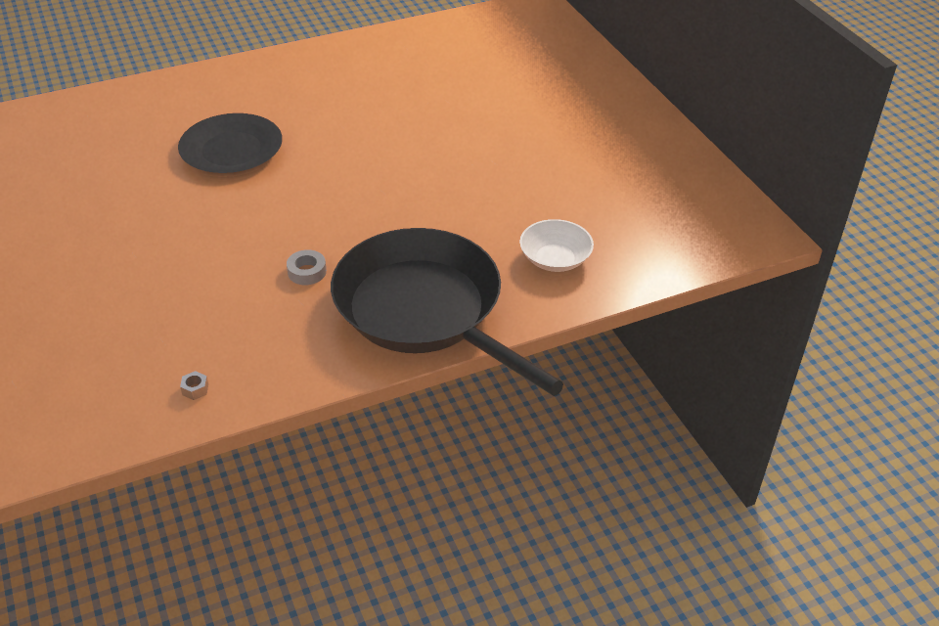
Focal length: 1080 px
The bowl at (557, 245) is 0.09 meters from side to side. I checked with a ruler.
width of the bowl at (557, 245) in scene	0.09 meters
